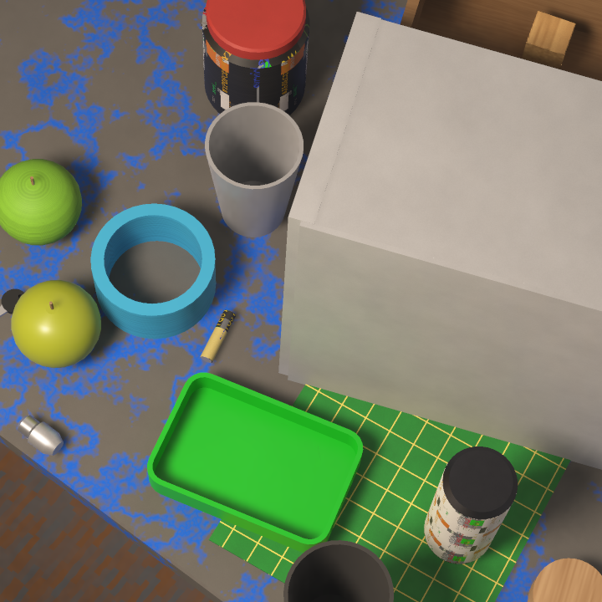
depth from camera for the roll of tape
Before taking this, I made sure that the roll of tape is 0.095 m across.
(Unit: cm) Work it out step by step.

True size = 9.5 cm (from the question)
Edge pixels: (92, 275), (215, 266)
Size in the image = √((215 - 92)² + (275 - 266)²) = 123 px
Focal length ≈ 1650 px
Depth = focal length · true size / size in the image = 1650 · 9.5 / 123 = 127.4 cm
